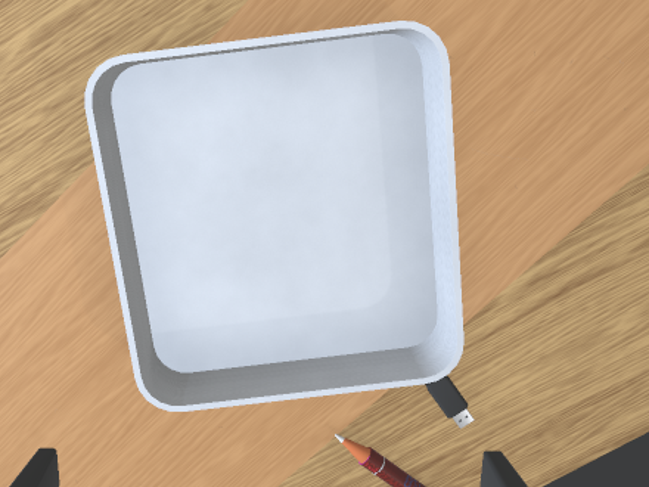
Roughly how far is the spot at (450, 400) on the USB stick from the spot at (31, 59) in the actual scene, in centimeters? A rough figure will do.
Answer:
37
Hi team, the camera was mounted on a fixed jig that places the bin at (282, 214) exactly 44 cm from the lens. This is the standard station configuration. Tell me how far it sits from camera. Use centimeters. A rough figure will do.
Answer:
44
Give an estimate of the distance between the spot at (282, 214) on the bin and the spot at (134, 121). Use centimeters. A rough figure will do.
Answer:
11
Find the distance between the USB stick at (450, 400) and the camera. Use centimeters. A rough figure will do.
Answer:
48
